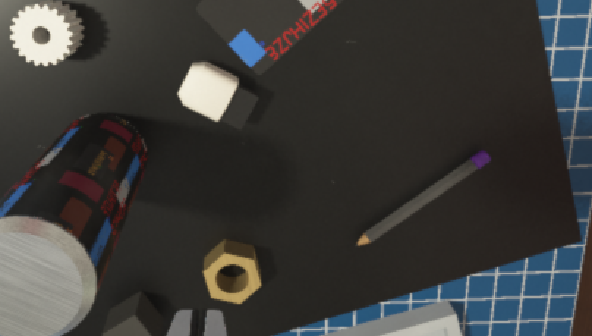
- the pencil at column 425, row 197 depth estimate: 345 mm.
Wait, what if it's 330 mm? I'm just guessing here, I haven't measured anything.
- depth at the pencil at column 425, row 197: 345 mm.
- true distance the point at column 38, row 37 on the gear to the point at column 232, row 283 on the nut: 190 mm.
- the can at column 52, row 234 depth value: 191 mm.
